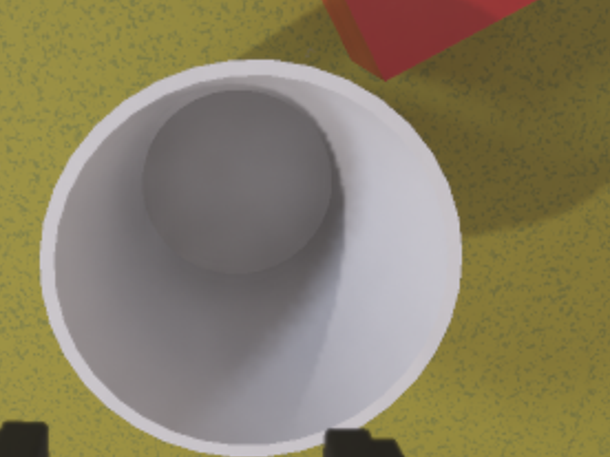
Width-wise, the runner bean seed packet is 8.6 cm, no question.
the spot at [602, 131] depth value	26 cm.
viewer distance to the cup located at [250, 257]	25.4 cm.
